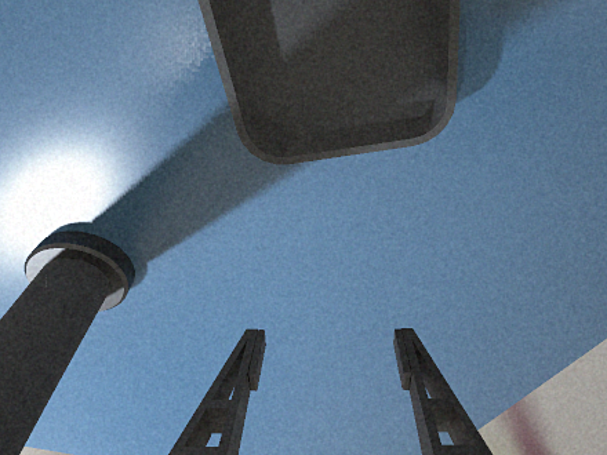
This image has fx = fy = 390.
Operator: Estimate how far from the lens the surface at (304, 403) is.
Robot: It's about 55.5 centimeters away.
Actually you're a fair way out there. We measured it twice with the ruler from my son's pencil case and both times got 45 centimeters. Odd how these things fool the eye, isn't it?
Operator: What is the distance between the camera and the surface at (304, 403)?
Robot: 45 centimeters from the camera.
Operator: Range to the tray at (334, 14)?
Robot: The depth is 20.1 centimeters.
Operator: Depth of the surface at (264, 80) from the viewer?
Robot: 22.5 centimeters from the camera.
